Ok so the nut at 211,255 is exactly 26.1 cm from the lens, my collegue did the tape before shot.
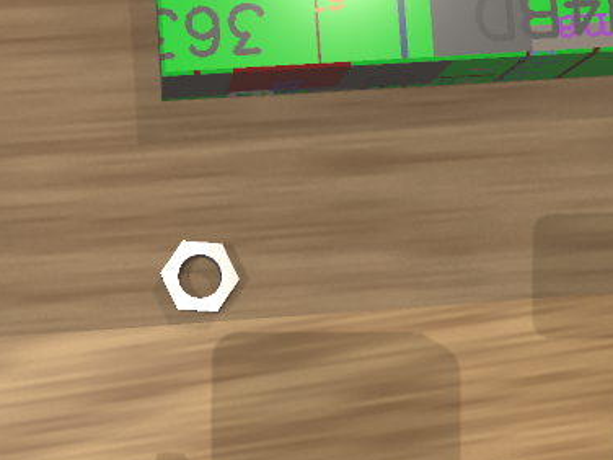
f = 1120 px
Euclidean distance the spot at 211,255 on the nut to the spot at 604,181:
9.9 cm
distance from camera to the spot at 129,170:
26.9 cm
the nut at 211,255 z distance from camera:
26.1 cm
